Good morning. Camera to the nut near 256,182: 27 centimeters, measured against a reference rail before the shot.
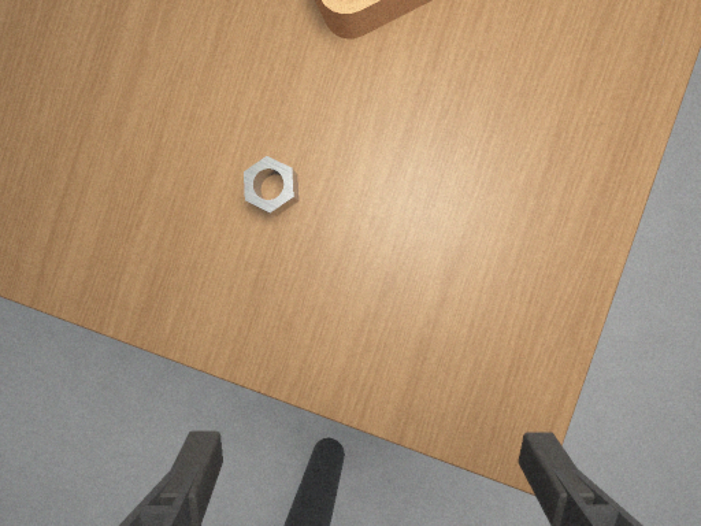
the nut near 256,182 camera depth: 27 centimeters
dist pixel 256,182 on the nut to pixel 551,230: 20 centimeters
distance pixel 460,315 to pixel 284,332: 12 centimeters
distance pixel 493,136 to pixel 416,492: 91 centimeters
